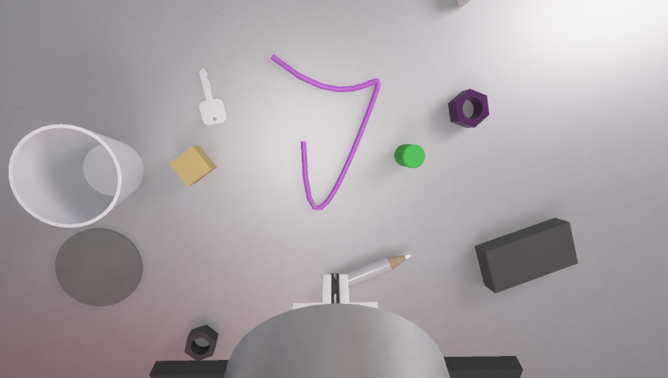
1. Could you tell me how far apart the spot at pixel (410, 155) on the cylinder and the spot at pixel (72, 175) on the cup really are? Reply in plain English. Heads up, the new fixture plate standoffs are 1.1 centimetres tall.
The distance is about 35.6 centimetres.
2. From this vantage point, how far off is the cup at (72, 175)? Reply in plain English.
I'd estimate 36.6 centimetres.
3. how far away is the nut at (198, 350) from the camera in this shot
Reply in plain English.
Around 41.9 centimetres.
